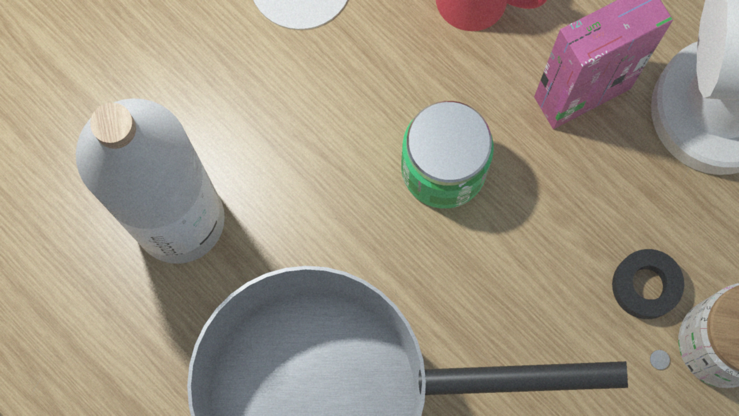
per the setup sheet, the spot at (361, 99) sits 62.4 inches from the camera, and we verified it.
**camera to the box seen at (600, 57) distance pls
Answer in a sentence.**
The scene depth at the box seen at (600, 57) is 53.1 inches.

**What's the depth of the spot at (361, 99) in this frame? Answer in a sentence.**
The camera sees the spot at (361, 99) at a depth of 62.4 inches.

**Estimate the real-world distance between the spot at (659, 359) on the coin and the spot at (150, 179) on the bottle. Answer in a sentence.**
The straight-line distance between the spot at (659, 359) on the coin and the spot at (150, 179) on the bottle is 26.2 inches.

